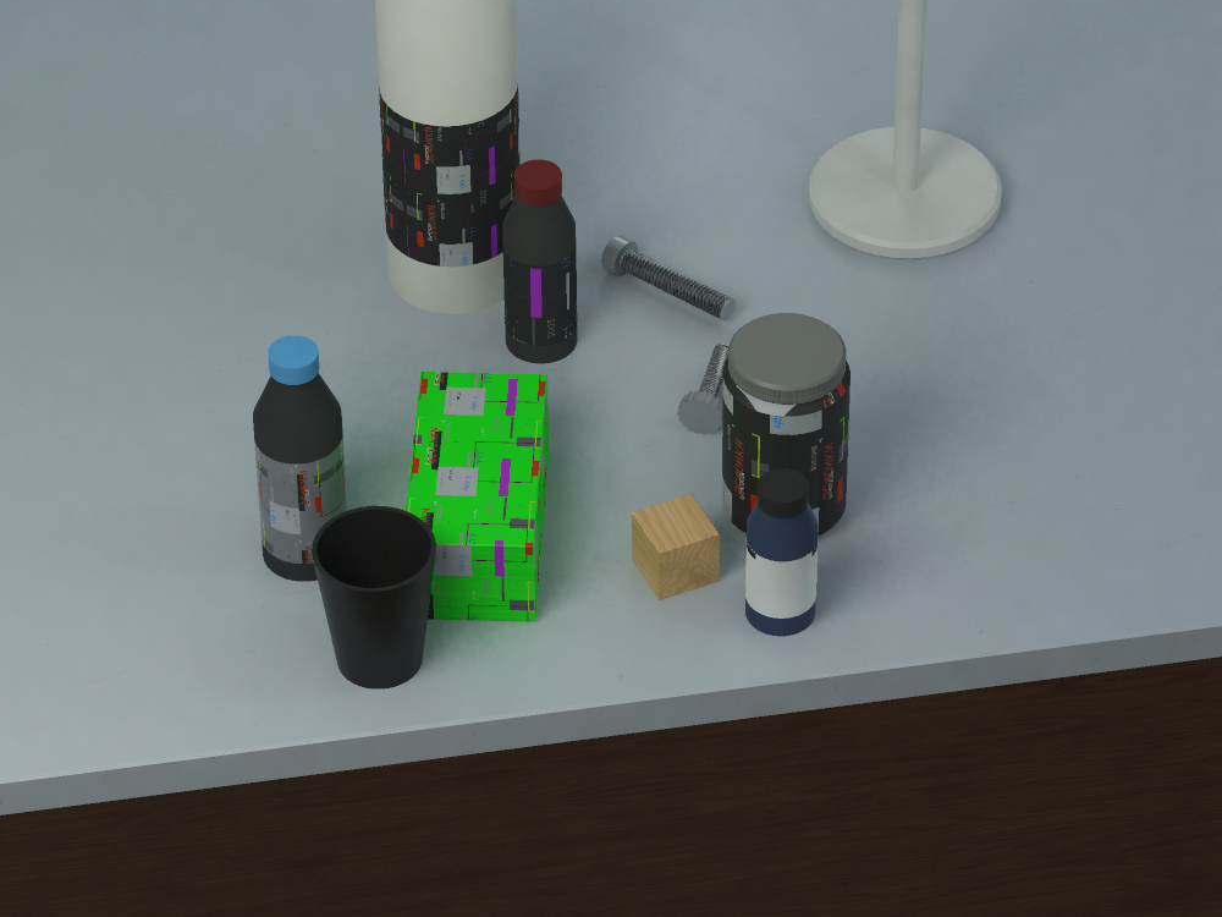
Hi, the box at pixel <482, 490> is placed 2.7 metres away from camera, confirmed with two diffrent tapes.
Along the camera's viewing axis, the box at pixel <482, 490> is 2.7 metres out.
